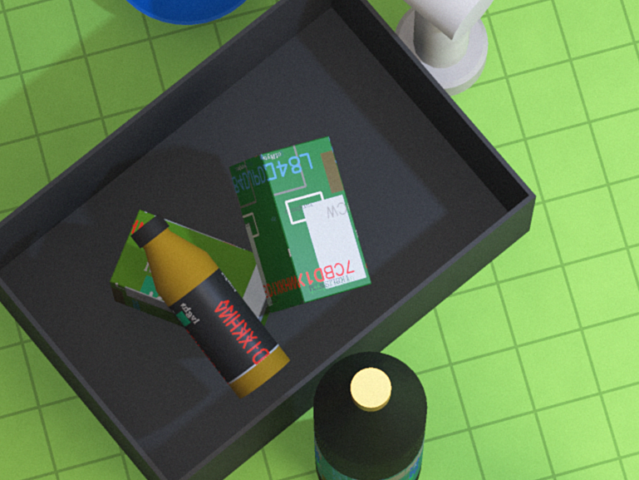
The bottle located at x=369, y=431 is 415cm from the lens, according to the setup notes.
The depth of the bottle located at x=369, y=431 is 415cm.
